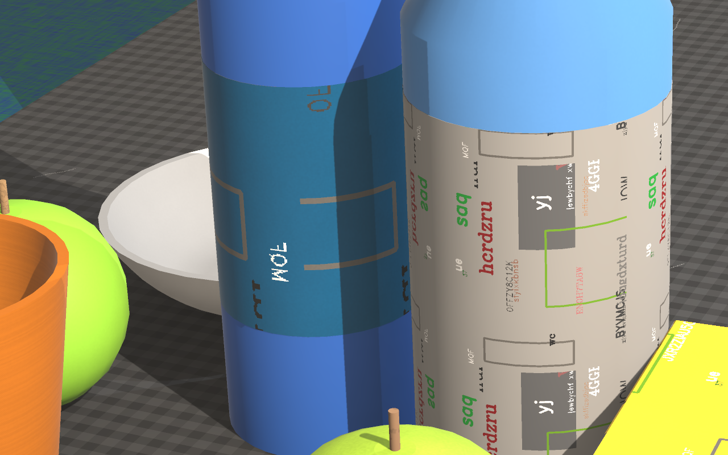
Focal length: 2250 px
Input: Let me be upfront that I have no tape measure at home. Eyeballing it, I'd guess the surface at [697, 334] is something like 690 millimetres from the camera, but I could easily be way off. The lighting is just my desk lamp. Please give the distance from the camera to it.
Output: 598 millimetres
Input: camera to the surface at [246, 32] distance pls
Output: 599 millimetres
